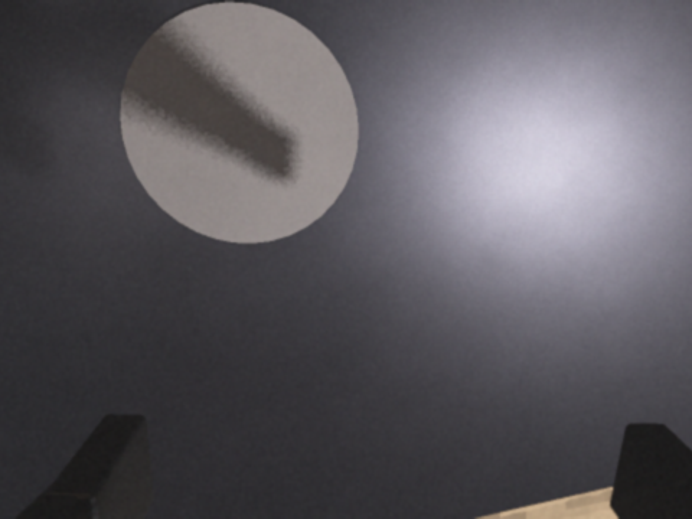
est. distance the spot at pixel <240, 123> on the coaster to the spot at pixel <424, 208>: 8.9 centimetres
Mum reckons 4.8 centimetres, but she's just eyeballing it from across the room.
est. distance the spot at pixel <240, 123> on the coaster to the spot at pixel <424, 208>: 8.9 centimetres
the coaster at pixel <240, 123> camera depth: 20.6 centimetres
